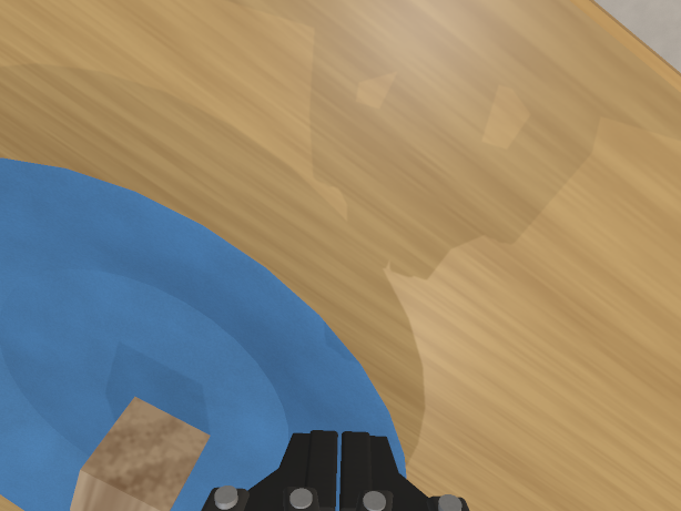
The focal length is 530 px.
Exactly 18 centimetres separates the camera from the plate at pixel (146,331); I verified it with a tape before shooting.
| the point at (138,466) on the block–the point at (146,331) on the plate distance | 4.8 centimetres |
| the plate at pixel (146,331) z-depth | 18 centimetres |
